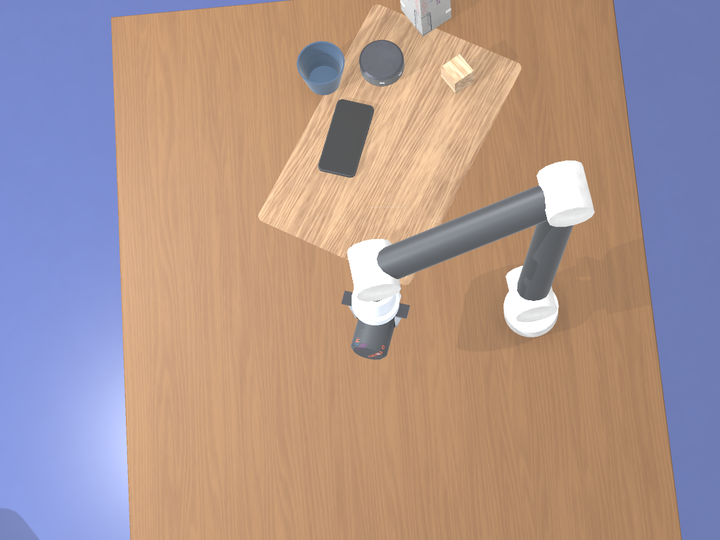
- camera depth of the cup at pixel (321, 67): 4.21 m
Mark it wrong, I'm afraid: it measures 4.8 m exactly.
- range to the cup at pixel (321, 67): 4.8 m
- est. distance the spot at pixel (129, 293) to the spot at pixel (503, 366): 0.81 m
